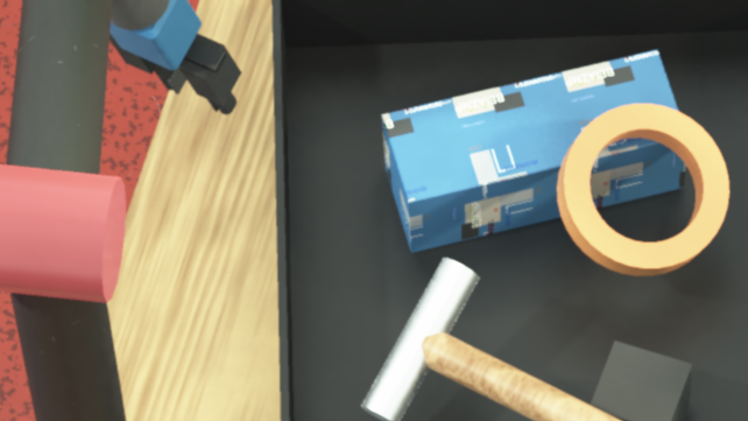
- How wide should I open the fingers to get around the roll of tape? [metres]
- Around 0.11 m.
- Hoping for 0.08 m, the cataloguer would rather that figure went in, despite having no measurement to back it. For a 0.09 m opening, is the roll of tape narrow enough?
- No.
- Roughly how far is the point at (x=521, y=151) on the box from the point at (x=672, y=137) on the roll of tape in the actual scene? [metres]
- Around 0.1 m.
